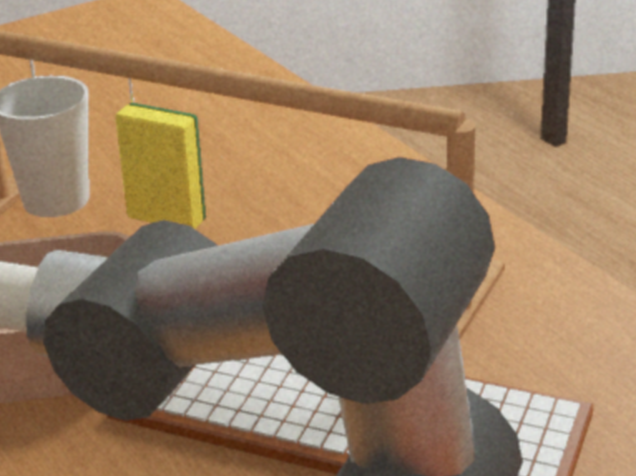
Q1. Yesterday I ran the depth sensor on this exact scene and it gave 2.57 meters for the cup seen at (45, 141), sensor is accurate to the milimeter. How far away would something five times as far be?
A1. That comes to 12.85 meters.

